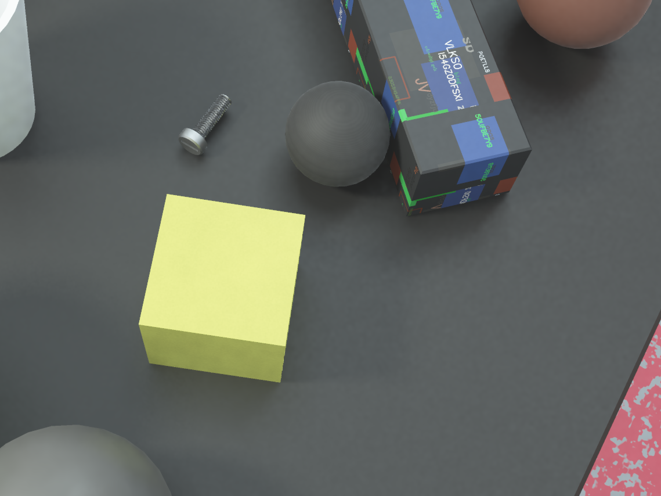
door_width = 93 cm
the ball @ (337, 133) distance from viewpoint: 36.6 cm.
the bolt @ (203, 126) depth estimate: 39.6 cm.
